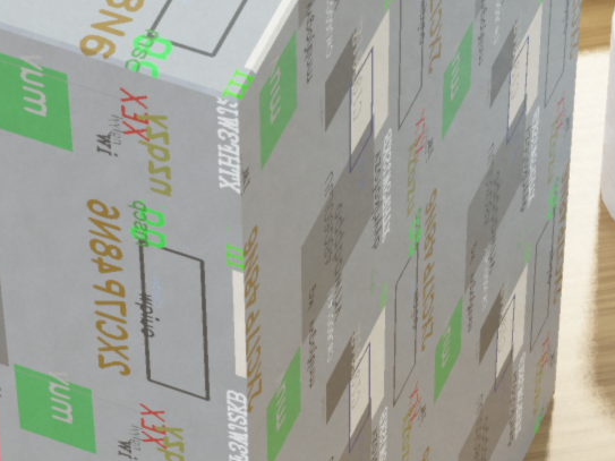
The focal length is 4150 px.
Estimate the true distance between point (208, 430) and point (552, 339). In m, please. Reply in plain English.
roughly 0.26 m
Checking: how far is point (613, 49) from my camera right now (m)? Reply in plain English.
Depth: 1.04 m.
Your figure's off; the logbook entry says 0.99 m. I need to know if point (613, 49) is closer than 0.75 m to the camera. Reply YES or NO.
NO.
